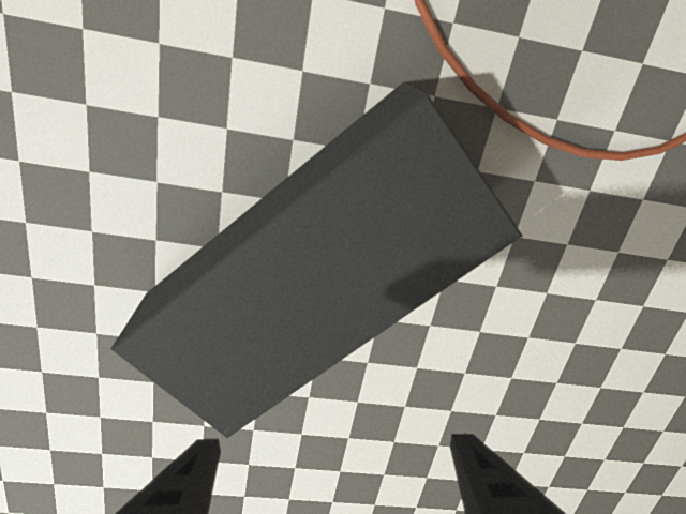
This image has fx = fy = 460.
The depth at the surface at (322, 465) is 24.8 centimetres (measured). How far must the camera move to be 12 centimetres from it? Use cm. That comes to 12.8 centimetres.
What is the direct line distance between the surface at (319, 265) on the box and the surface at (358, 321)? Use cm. I get 2.6 centimetres.
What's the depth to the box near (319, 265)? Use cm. That's 15.2 centimetres.
